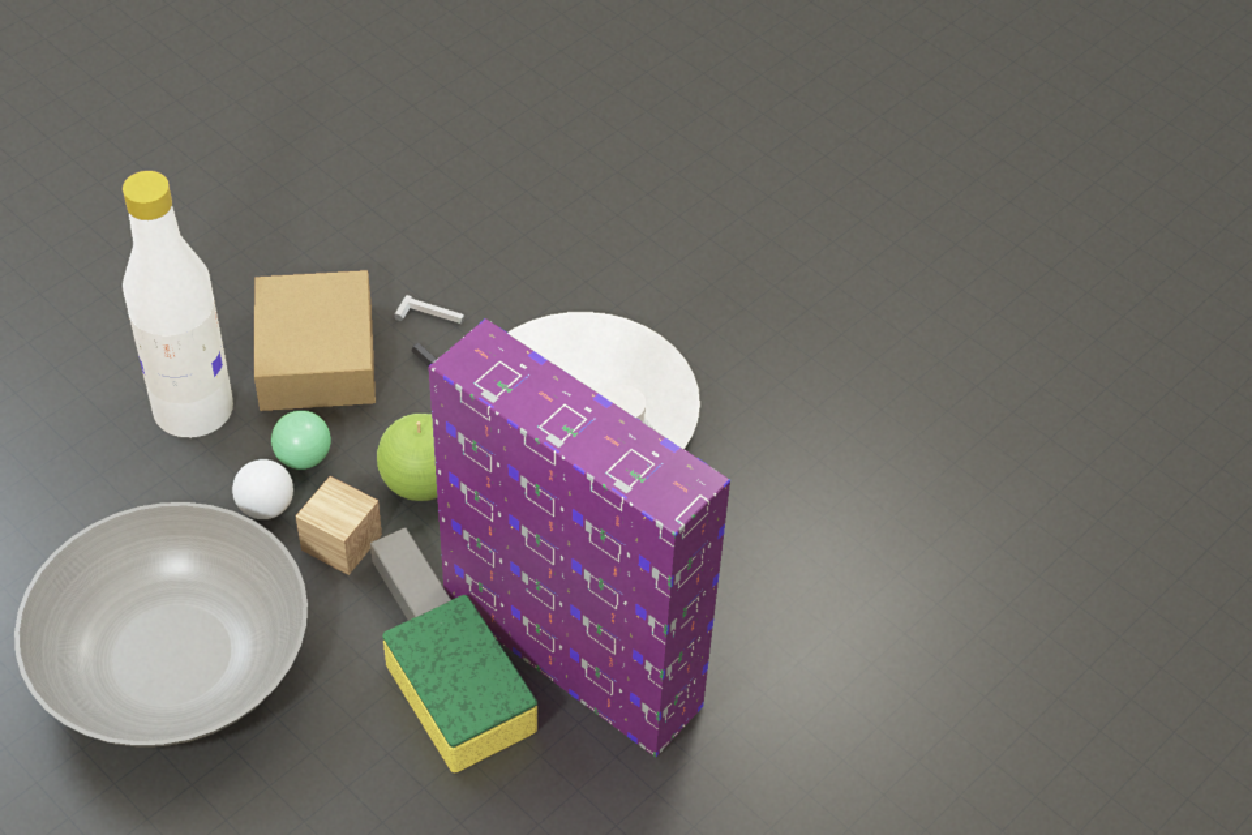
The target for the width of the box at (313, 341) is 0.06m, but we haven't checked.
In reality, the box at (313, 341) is 0.09m wide.
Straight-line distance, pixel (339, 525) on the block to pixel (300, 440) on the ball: 0.08m.
